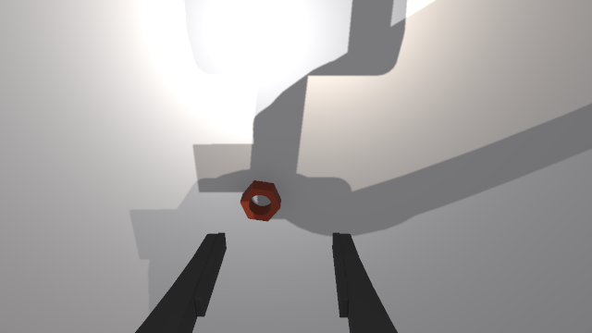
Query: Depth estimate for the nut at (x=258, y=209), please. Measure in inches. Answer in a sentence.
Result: It's 7.1 in away.
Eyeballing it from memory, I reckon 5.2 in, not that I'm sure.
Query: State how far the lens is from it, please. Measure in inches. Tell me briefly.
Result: Somewhere near 7.1 in.
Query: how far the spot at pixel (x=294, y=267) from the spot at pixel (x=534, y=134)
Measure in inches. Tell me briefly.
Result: Straight line: 5 in.
